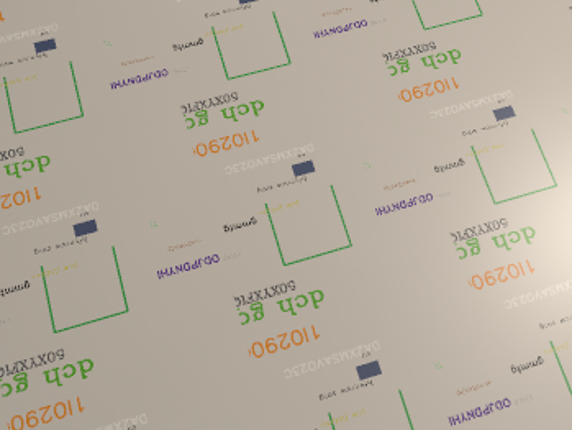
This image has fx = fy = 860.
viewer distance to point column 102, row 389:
0.19 m
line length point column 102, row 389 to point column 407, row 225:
0.07 m
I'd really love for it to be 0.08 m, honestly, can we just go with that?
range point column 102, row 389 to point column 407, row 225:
0.07 m
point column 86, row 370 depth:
0.19 m
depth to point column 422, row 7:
0.22 m
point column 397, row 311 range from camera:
0.19 m
